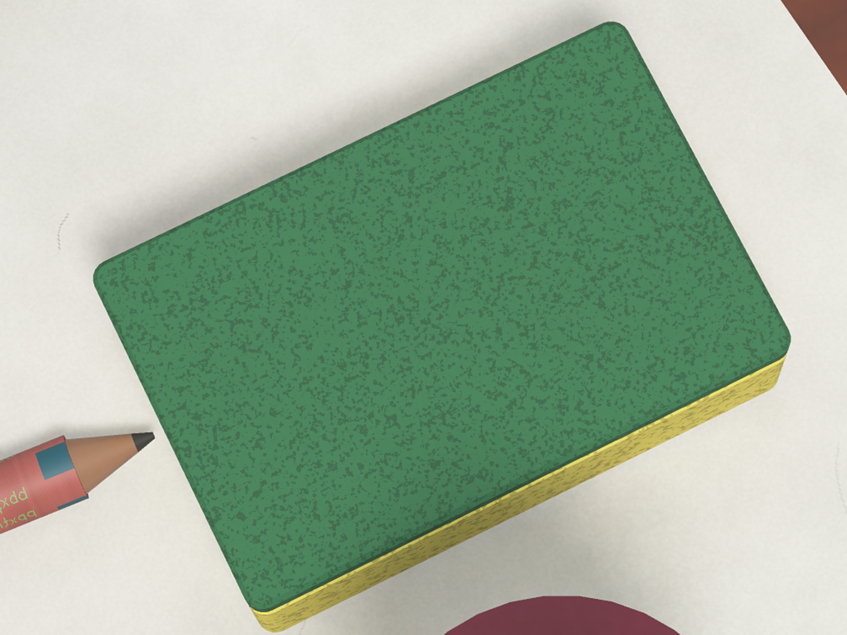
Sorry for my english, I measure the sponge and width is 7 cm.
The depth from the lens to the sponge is 53 cm.
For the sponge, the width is 7 cm.
